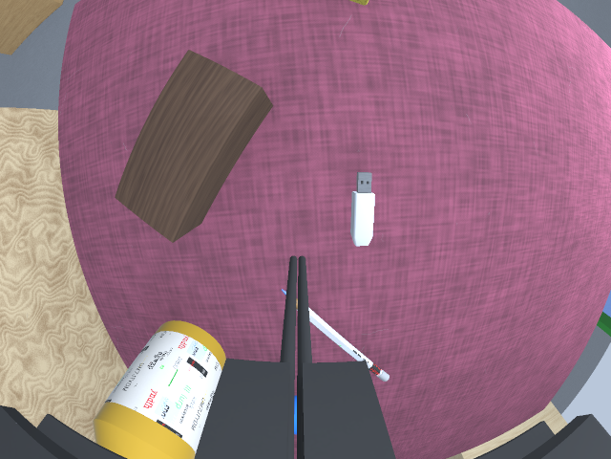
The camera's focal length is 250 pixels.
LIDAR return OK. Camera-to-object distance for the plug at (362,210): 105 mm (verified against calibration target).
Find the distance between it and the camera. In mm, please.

105 mm

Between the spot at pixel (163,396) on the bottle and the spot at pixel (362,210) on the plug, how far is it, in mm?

124 mm

